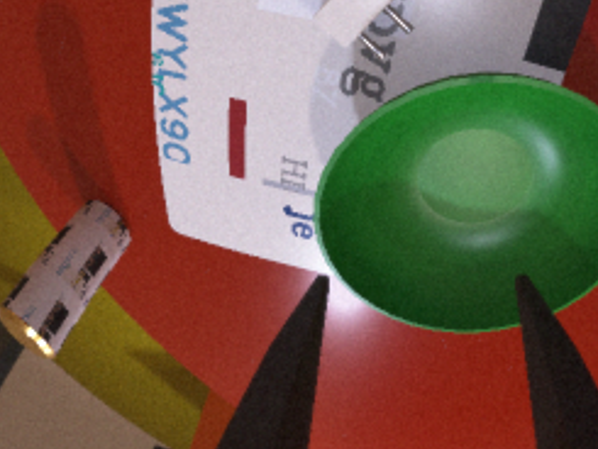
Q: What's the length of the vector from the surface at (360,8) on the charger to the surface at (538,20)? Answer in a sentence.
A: The Euclidean distance from the surface at (360,8) on the charger to the surface at (538,20) measures 0.089 m.
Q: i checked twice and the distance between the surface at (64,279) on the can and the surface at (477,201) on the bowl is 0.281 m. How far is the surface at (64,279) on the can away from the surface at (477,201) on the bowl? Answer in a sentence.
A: The straight-line distance between the surface at (64,279) on the can and the surface at (477,201) on the bowl is 0.281 m.
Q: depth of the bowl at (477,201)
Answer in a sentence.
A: The scene depth at the bowl at (477,201) is 0.222 m.
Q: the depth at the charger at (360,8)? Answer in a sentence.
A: Seen from the camera, the charger at (360,8) lies at a depth of 0.16 m.
